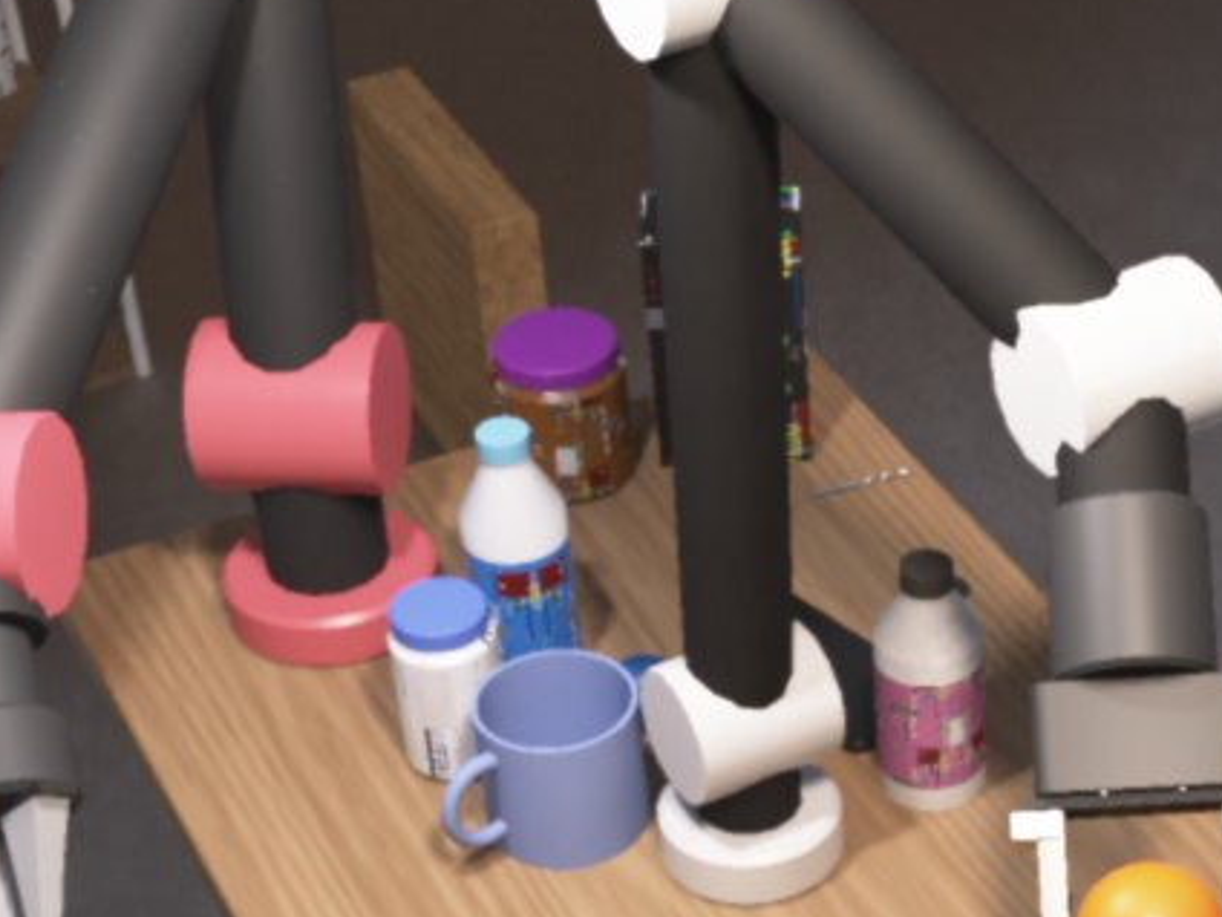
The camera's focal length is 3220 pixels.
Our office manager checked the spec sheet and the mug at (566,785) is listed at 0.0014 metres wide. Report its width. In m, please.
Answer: I think there's been a mix-up: it looks like 0.1 metres, not 0.0014 metres.
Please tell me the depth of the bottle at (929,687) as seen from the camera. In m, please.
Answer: 1.76 metres, roughly.
